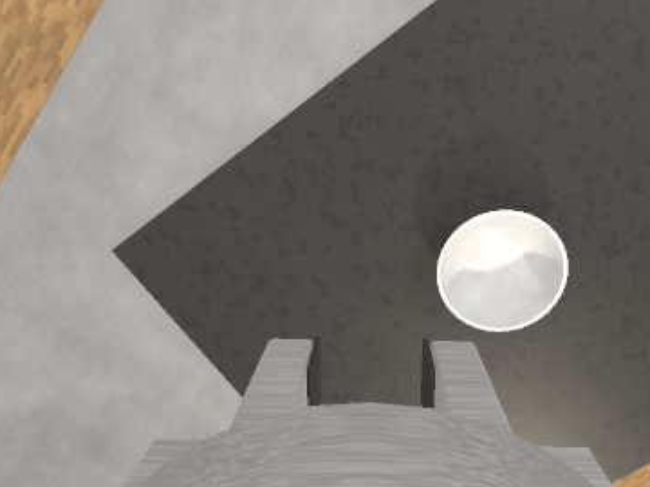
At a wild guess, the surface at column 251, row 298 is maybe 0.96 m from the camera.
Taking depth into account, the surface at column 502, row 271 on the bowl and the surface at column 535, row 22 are 0.182 m apart.
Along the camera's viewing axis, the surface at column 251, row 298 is 0.44 m out.
